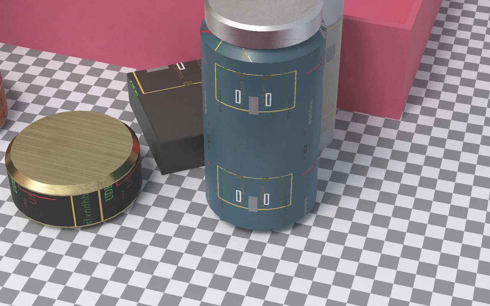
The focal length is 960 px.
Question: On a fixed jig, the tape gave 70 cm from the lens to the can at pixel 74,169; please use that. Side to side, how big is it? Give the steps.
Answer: Distance from the camera ≈ 70.0 cm (given)
Endpoints: (8, 179), (140, 159)
Span in the image = √((140 - 8)² + (179 - 159)²) = 134 px
Actual span = distance from the camera × span in the image / focal length = 70.0 × 134 / 960 = 9.8 cm
